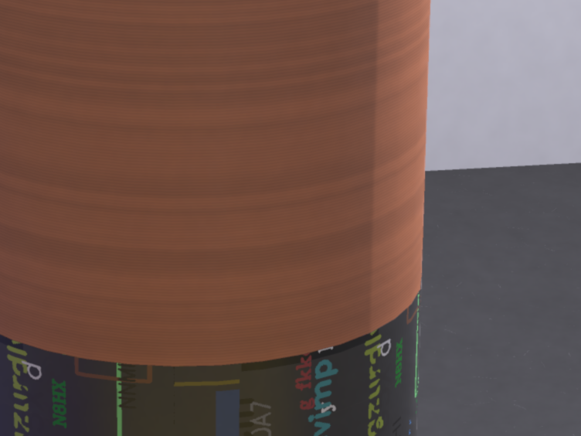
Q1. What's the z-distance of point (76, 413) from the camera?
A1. Measured from the camera, point (76, 413) is 40.7 centimeters away.

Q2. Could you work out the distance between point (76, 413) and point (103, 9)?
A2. A string stretched from point (76, 413) to point (103, 9) would measure 7.2 centimeters.

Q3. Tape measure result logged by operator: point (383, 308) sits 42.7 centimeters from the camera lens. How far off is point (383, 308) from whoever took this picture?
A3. The range from the camera to point (383, 308) is 42.7 centimeters.

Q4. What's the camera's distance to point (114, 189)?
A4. Point (114, 189) sits 40 centimeters from the camera.

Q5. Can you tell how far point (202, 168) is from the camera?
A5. The z-distance from the camera to point (202, 168) is 39.8 centimeters.

